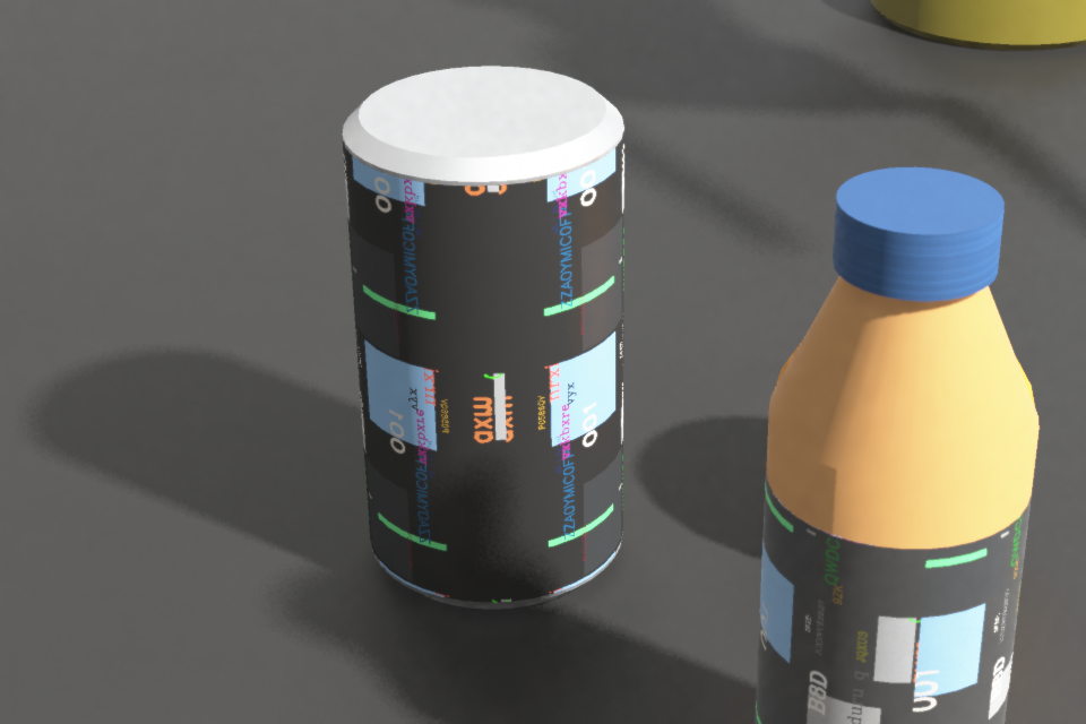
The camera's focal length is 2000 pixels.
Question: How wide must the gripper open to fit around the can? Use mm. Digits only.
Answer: 64

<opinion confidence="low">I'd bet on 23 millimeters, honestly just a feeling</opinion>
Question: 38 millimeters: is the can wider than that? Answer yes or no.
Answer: yes

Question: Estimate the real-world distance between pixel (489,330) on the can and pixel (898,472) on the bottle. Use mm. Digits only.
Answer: 127

